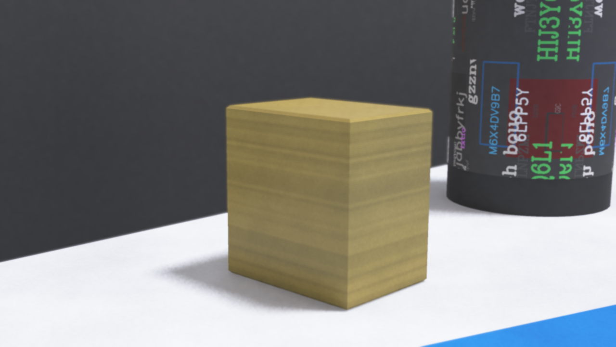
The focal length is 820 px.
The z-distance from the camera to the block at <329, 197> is 213 mm.
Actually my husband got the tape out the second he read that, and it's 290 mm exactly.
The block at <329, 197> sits 290 mm from the camera.
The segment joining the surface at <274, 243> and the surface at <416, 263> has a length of 56 mm.
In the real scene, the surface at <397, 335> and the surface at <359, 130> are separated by 70 mm, point to point.
